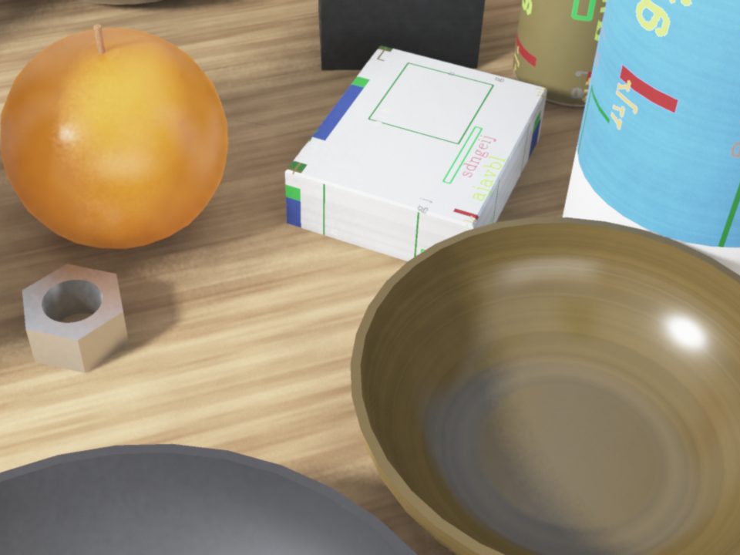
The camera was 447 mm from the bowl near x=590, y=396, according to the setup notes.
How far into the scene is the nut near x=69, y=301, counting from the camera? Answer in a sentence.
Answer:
The camera is 470 mm from the nut near x=69, y=301.
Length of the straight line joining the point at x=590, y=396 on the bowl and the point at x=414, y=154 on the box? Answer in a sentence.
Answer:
I get 137 mm.
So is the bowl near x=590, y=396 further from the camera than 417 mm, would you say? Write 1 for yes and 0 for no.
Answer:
1
